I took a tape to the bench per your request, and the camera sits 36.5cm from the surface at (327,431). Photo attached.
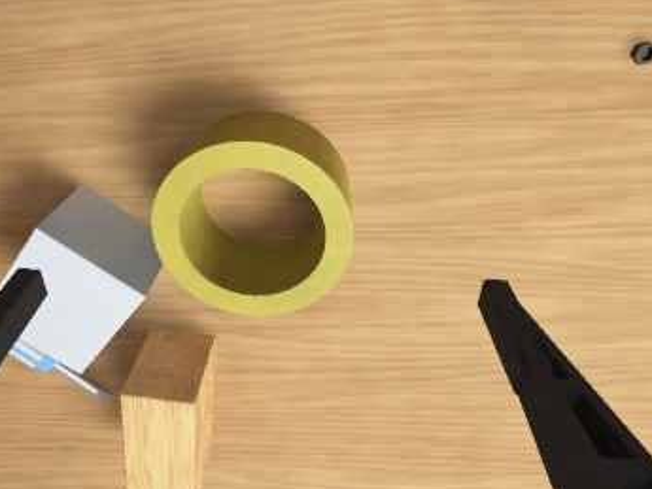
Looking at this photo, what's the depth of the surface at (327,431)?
Using the given value, 36.5cm.
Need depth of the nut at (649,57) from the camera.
That's 21.8cm.
